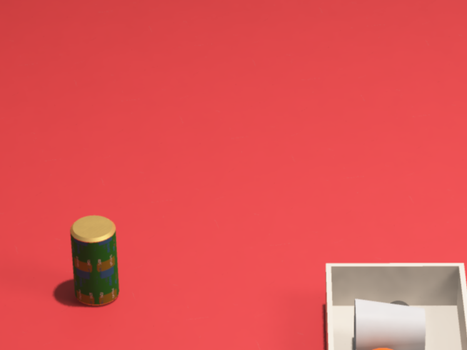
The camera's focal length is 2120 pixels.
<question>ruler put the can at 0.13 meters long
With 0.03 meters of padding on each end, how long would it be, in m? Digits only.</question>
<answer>0.19</answer>
